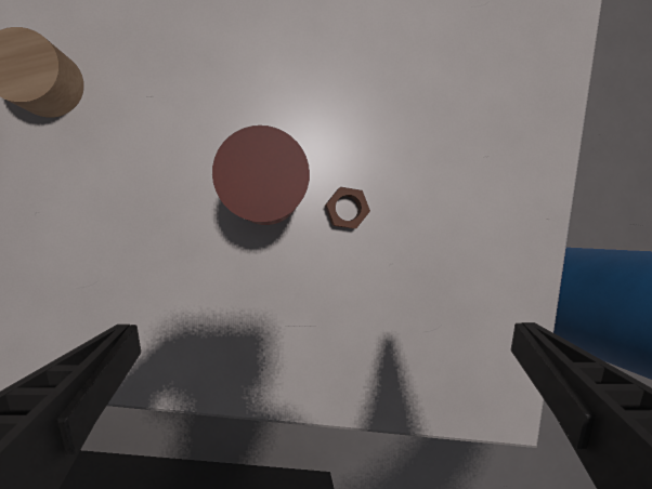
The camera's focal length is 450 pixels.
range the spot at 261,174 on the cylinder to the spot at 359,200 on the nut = 7.1cm
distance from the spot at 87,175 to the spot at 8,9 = 8.5cm
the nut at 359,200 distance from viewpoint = 22.4cm
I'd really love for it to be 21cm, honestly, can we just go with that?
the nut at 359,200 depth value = 22.4cm
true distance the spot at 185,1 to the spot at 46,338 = 17.6cm
